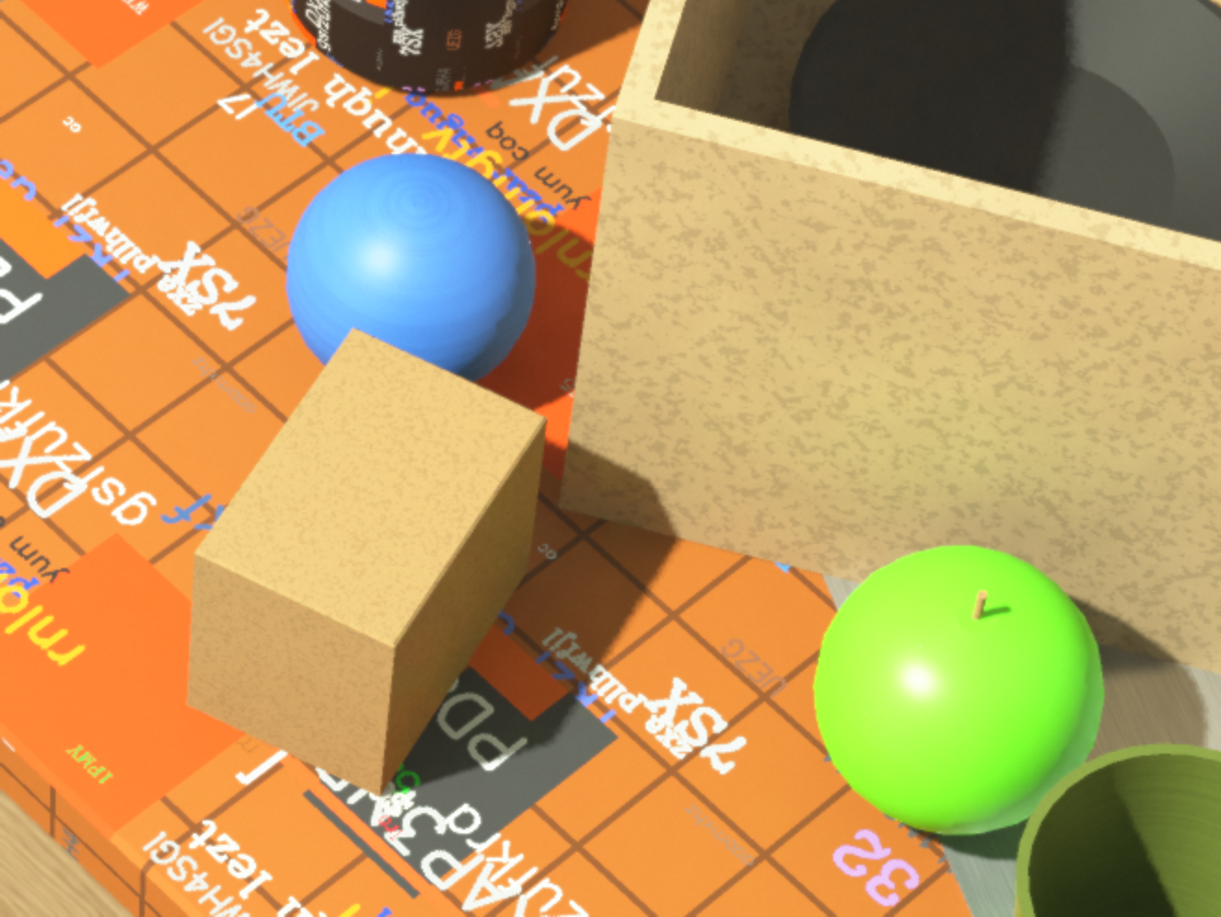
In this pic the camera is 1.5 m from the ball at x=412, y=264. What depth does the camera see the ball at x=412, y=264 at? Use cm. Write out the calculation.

Distance from the camera = 150.0 cm (given)
There's nothing to calculate: the depth is 150.0 cm.
